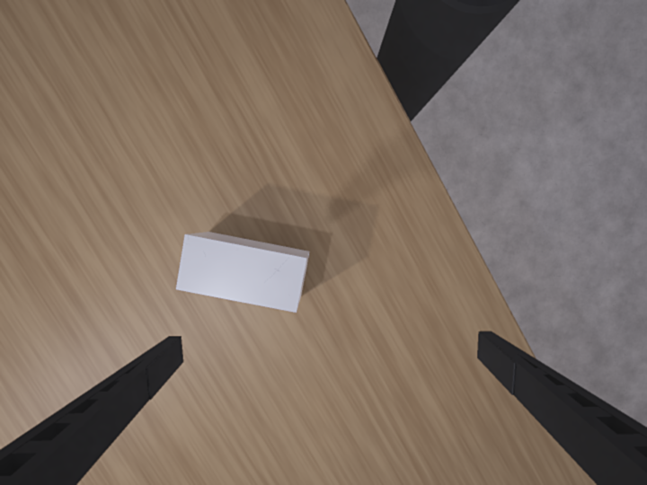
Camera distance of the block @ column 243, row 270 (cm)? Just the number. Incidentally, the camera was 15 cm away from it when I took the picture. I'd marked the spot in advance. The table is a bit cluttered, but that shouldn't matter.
15

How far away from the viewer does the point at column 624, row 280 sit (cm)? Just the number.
68.8

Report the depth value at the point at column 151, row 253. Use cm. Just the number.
18

